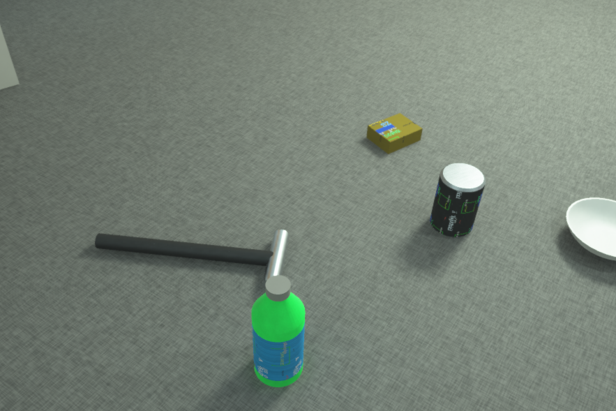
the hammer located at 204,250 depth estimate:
0.941 m.
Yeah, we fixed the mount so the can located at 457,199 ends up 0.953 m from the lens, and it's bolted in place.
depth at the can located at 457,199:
0.953 m.
